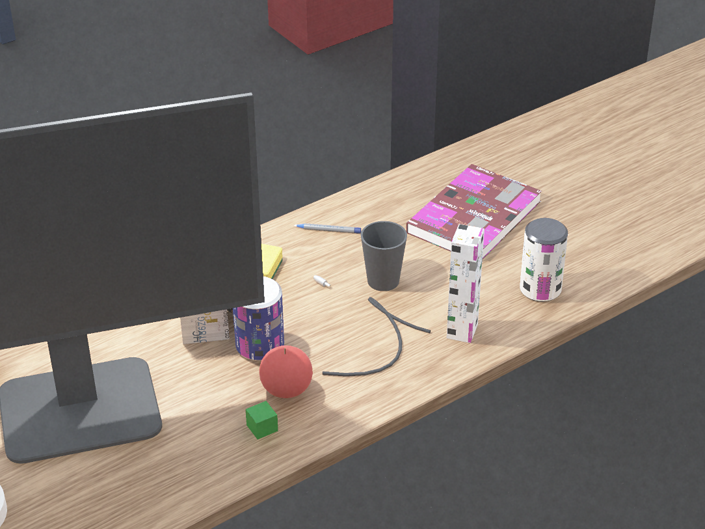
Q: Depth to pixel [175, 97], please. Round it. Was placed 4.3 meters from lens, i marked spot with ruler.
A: 4.3 meters
